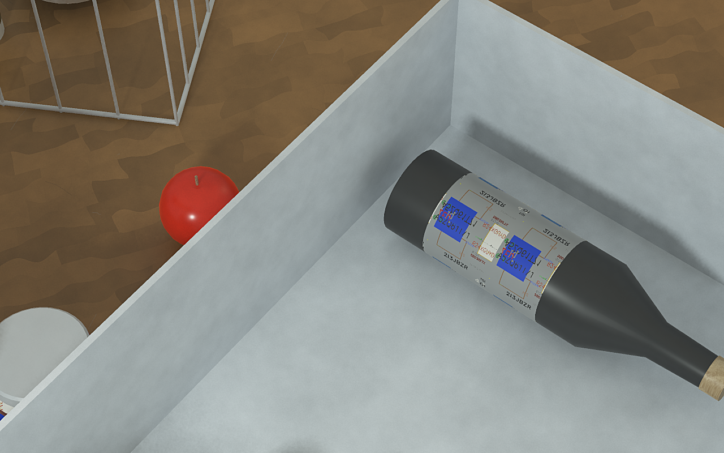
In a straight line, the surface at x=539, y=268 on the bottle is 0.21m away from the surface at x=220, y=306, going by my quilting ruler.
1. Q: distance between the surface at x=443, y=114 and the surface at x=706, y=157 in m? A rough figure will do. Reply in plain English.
It comes to 0.22m.
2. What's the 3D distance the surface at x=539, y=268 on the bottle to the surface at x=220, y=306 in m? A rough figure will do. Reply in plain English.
From what you told me, 0.21m.
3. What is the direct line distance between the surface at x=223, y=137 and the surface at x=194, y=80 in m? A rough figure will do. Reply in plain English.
Straight line: 0.06m.
